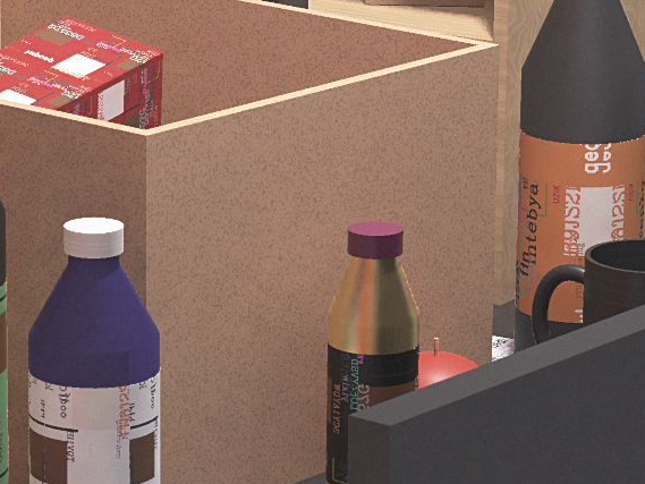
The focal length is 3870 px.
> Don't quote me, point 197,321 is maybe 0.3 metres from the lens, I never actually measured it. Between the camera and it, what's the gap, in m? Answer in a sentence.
The camera sees point 197,321 at a depth of 2.1 metres.
